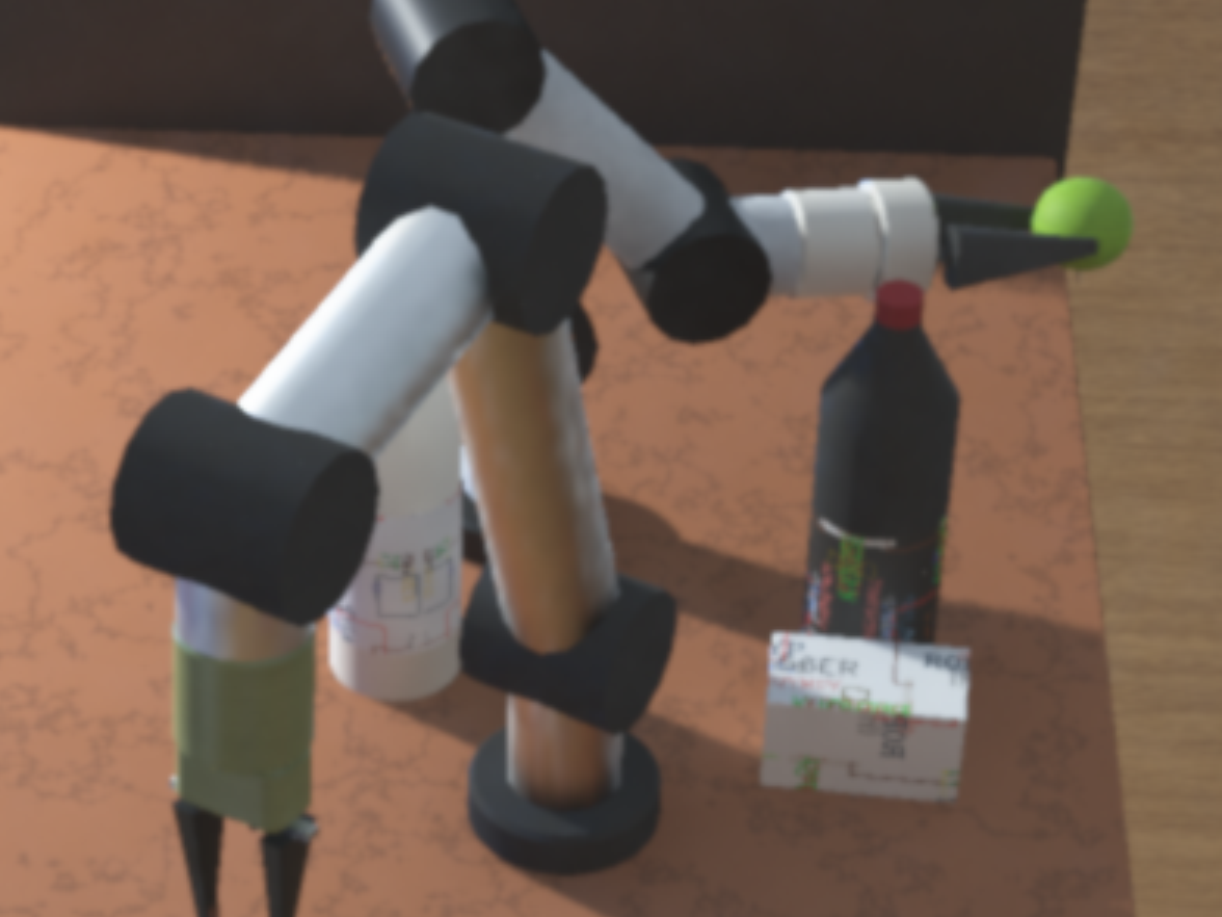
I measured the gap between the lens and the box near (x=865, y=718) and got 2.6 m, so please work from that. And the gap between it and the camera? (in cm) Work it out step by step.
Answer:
Distance ~ 260.0 cm, as given
Answer: 260.0 cm
